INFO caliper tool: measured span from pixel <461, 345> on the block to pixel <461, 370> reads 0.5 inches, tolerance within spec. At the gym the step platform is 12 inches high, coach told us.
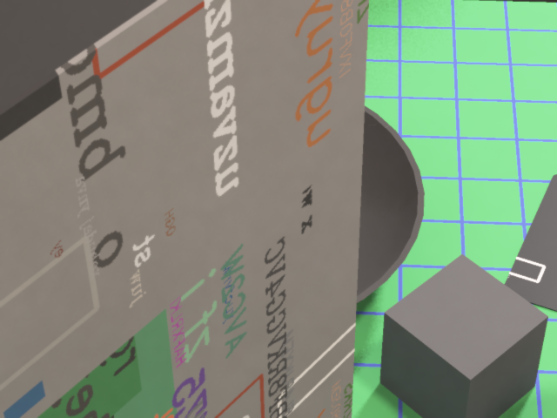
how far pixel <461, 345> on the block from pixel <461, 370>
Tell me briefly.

Based on your figure, 0.5 inches.

